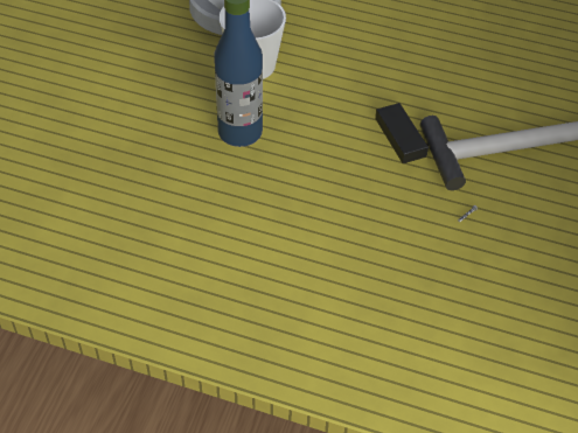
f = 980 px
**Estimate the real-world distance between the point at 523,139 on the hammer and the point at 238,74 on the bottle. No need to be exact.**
About 39 cm.

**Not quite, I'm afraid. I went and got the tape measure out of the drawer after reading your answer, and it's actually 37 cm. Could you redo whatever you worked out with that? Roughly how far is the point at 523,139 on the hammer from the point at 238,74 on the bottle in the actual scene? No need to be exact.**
Straight line: 37 cm.

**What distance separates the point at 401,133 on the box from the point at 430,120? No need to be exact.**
I get 4 cm.

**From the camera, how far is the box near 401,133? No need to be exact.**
That's 123 cm.

